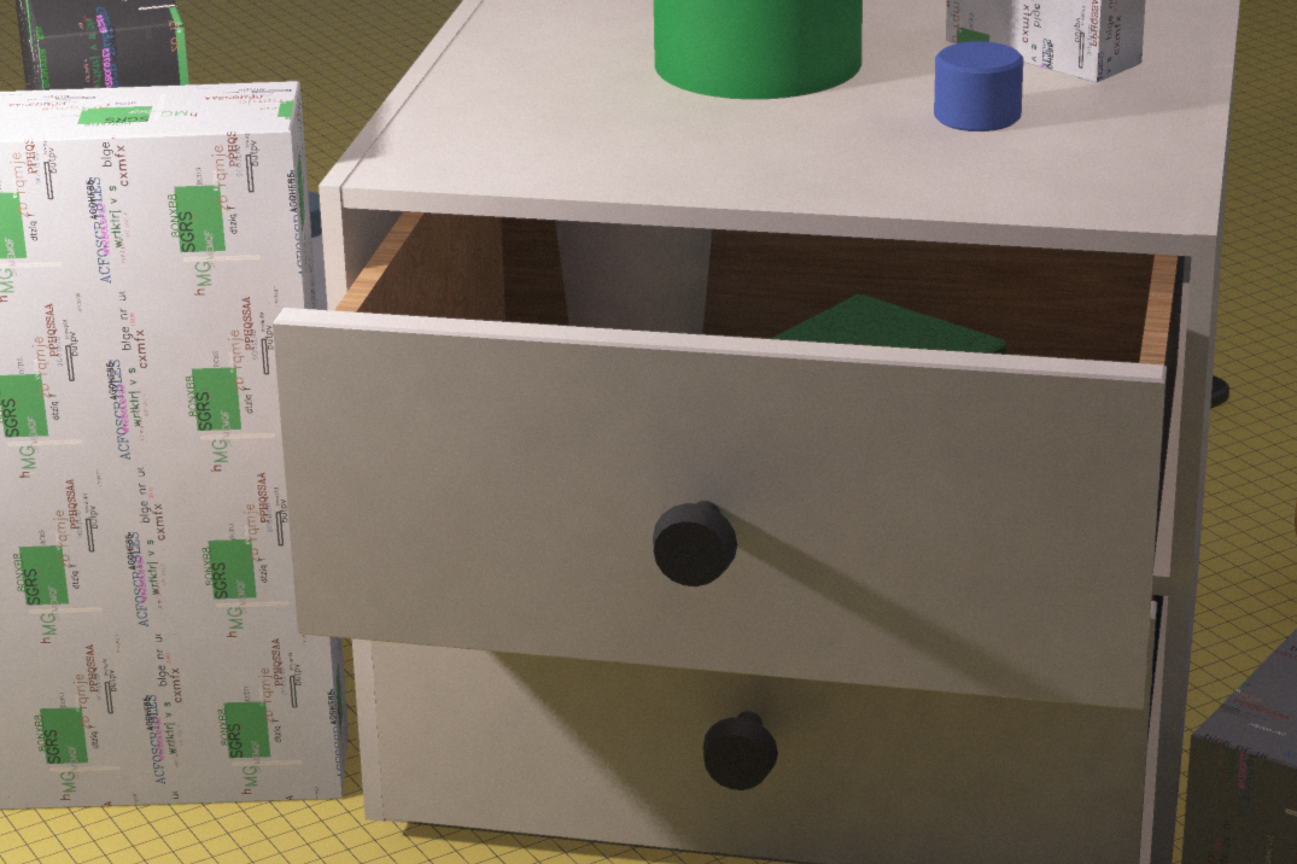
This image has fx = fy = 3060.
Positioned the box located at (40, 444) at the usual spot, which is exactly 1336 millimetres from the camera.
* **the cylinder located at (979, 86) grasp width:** 36 millimetres
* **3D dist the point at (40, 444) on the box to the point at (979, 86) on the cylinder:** 432 millimetres
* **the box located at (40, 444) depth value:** 1336 millimetres
